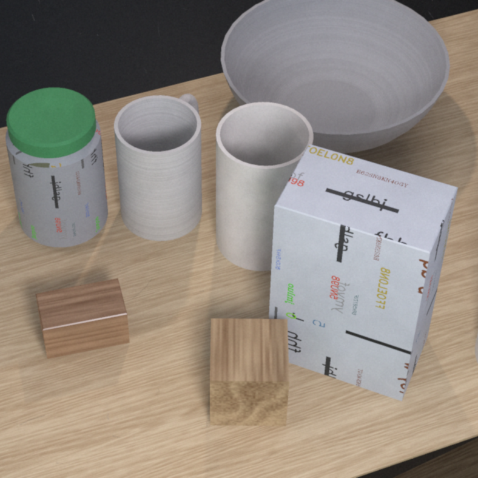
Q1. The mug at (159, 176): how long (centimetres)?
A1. 11.5

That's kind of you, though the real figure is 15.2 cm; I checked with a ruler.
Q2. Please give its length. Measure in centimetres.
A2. 15.2

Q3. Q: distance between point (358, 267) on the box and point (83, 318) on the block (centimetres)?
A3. 28

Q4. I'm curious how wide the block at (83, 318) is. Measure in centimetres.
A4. 8.2

